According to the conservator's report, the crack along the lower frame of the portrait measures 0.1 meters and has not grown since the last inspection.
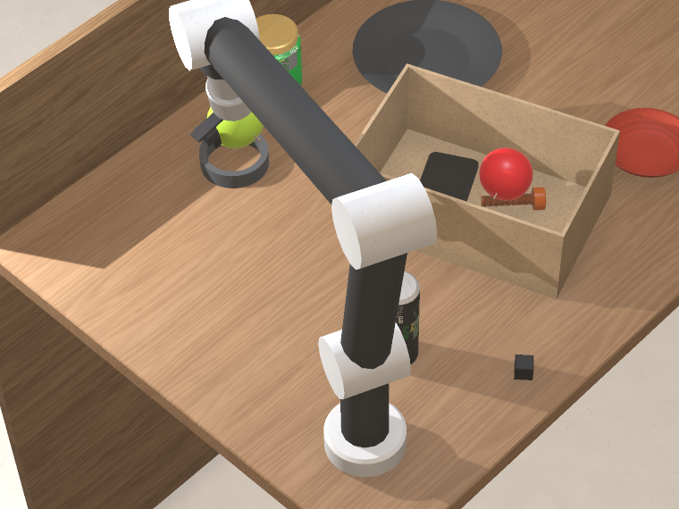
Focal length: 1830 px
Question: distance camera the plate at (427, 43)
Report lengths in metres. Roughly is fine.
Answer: approx. 2.6 meters

